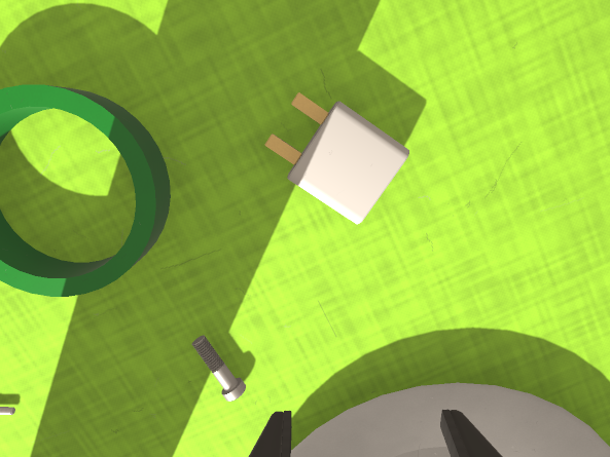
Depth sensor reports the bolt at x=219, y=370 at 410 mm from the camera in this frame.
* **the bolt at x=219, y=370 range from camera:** 410 mm
